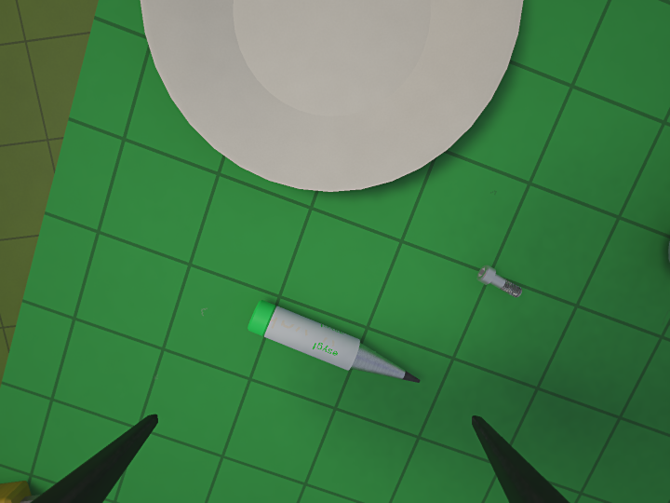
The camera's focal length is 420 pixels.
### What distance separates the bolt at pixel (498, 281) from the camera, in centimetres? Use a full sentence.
In camera coordinates, the bolt at pixel (498, 281) has a depth of 21.3 cm.

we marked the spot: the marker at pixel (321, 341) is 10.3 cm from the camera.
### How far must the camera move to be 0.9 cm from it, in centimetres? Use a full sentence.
Going by the figure you gave, it's 9.4 cm.

